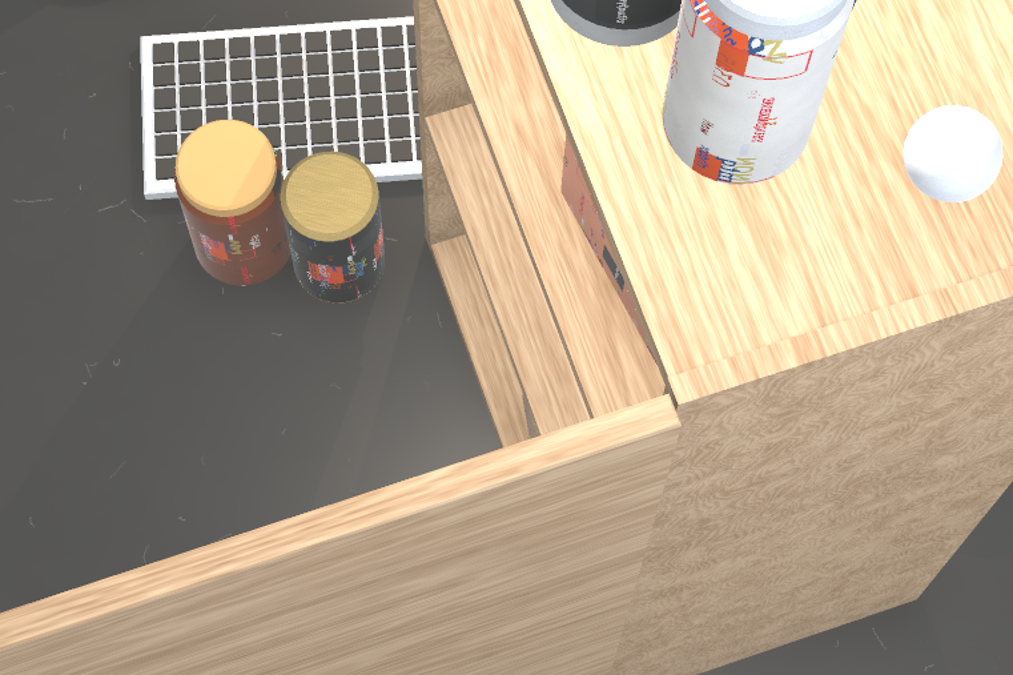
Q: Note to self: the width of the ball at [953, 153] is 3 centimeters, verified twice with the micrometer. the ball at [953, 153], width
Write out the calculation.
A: True size = 3.0 cm (your figure)
No estimate is needed, so the answer is 3.0 cm.
